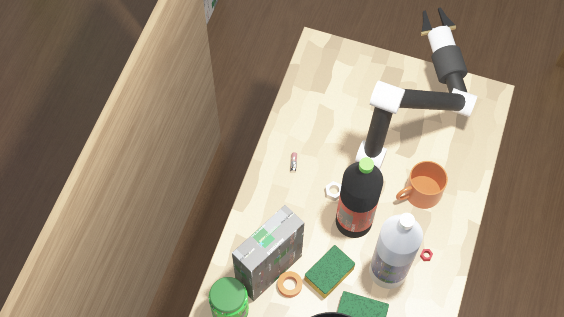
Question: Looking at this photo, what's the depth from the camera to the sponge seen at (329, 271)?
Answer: That's 1.85 meters.

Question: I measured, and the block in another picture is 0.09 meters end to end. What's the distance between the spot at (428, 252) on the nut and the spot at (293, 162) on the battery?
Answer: Estimated: 0.39 meters.

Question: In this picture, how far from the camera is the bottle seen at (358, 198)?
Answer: Its depth is about 1.73 meters.

